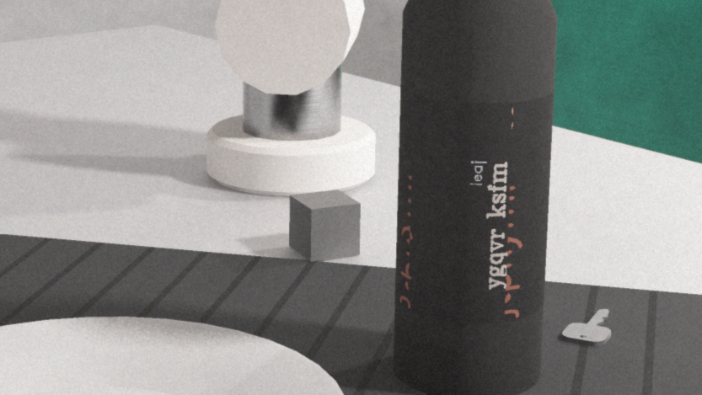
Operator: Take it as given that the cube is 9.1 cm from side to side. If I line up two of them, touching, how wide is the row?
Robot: 18.2 cm
